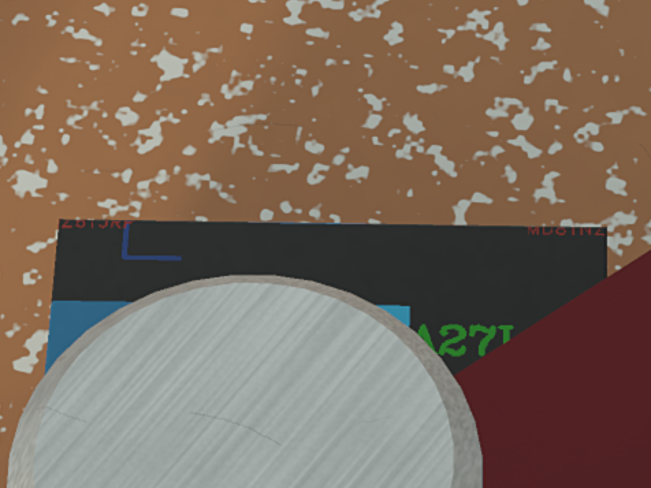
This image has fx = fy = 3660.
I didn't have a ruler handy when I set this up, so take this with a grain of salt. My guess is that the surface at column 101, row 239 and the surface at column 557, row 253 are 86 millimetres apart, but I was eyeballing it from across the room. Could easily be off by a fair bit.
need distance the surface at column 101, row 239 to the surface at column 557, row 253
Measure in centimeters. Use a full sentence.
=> From the surface at column 101, row 239 to the surface at column 557, row 253 it is 10.8 cm.
